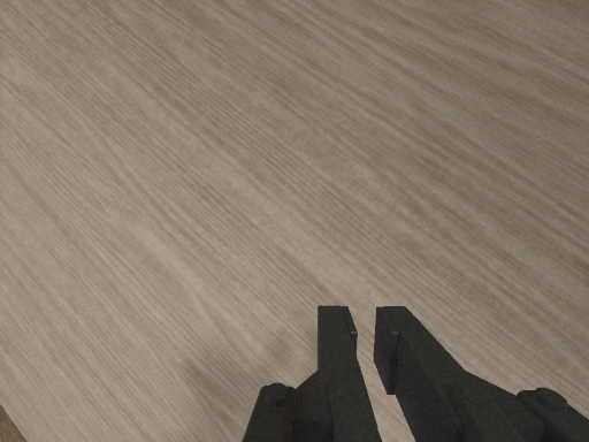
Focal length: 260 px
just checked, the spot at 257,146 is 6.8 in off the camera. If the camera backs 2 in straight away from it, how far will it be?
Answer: 8.8 in
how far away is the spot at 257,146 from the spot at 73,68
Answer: 7.7 in
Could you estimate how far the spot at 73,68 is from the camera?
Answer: 8.9 in
